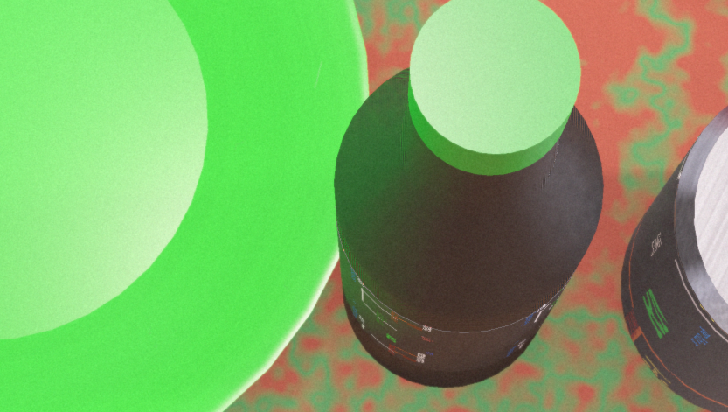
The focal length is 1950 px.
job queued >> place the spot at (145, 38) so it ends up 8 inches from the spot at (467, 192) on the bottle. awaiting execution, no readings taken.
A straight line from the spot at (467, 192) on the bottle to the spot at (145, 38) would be 9 inches long.
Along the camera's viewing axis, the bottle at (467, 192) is 15 inches out.
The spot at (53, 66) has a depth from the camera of 23 inches.
